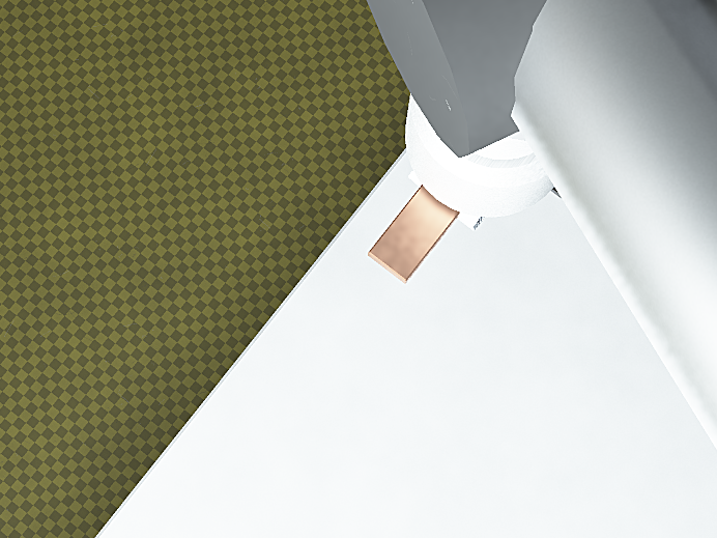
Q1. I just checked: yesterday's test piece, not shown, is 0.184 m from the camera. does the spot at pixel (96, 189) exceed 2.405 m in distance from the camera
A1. no

